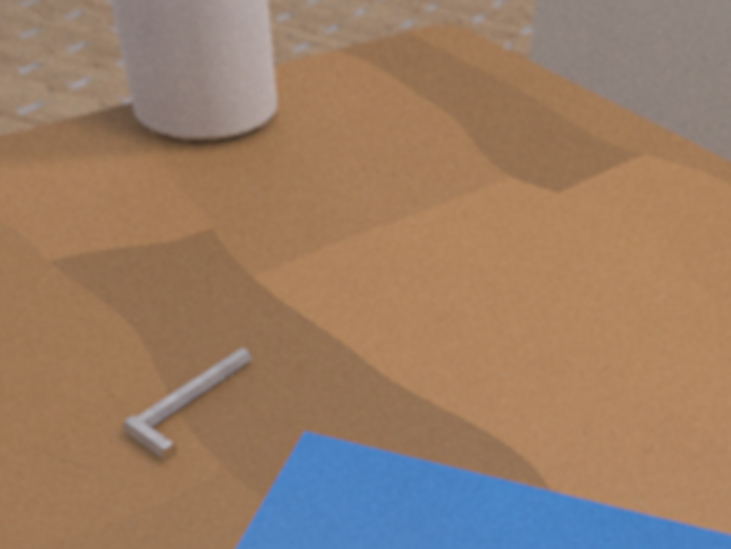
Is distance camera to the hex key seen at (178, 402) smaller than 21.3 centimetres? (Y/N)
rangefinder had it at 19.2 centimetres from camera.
Y
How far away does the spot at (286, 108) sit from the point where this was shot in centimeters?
It's 30.9 centimetres away.
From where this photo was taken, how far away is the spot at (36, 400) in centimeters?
That's 19.8 centimetres.
